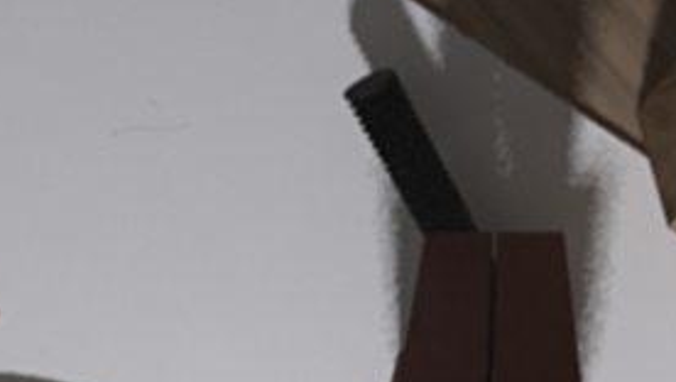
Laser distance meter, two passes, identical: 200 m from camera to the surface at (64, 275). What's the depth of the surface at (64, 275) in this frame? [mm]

About 204 mm, going by the photo. Is 200 m a typo?

